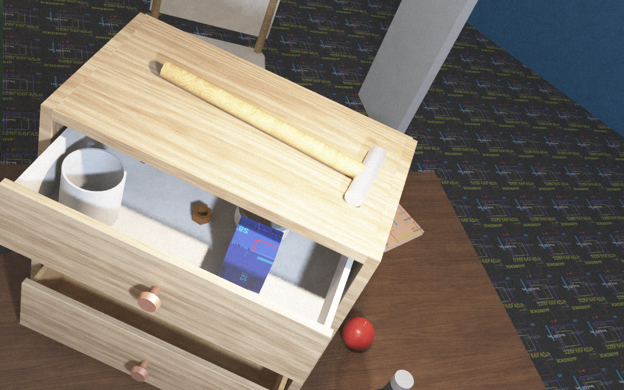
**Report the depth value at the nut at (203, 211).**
about 102.4 cm

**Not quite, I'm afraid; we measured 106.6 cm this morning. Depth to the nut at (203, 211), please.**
106.6 cm

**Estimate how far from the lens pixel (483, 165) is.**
about 344.3 cm

